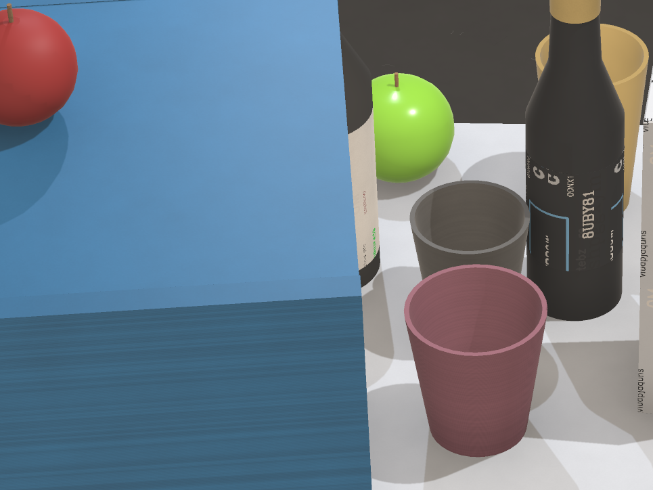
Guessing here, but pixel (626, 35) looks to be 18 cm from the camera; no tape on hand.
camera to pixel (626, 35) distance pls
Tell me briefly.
The camera is separated from pixel (626, 35) by 198 cm.

